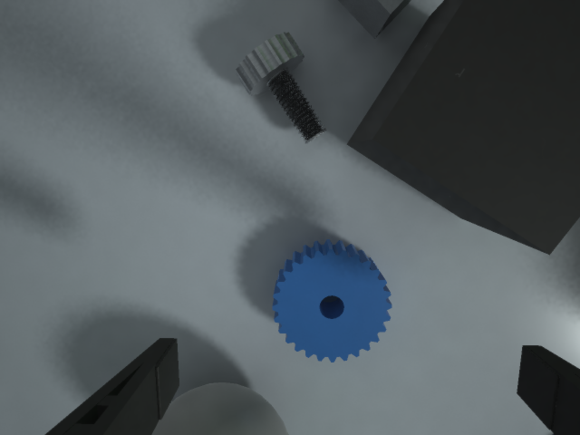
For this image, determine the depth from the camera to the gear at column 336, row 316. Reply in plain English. About 14.6 cm from the camera.
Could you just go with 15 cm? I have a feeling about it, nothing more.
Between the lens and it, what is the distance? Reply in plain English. Approximately 14.6 cm.
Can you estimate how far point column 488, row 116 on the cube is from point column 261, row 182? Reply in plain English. 8.7 cm
